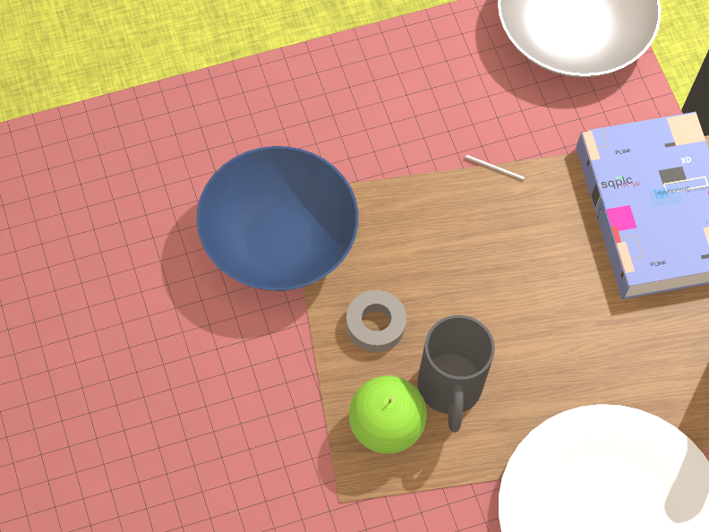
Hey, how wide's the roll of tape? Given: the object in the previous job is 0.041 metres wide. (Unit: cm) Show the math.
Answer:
Distance ≈ 156.4 cm
Edge pixels: (346, 321), (405, 321)
Span in pixels = 405 − 346 = 59 px
Focal length ≈ 1470 px
Physical span = distance × span in pixels / focal length = 156.4 × 59 / 1470 = 6.3 cm
